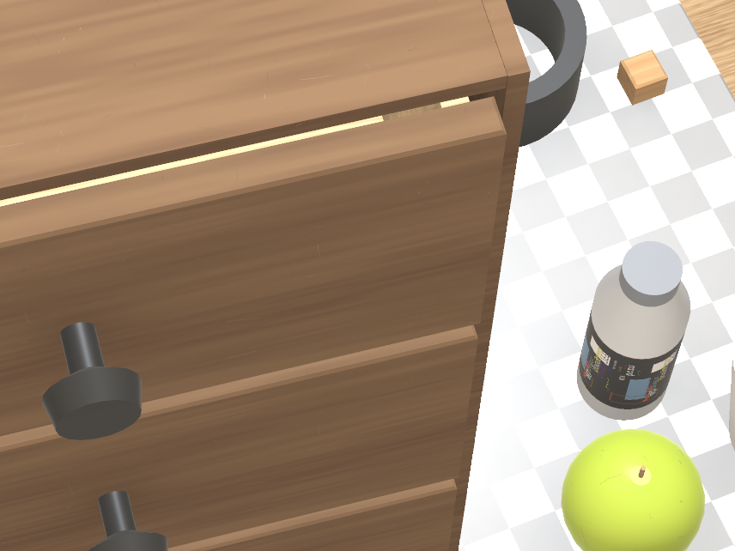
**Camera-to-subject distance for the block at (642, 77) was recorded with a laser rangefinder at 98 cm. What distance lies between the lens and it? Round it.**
98 cm.

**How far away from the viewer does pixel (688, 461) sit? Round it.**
87 cm.

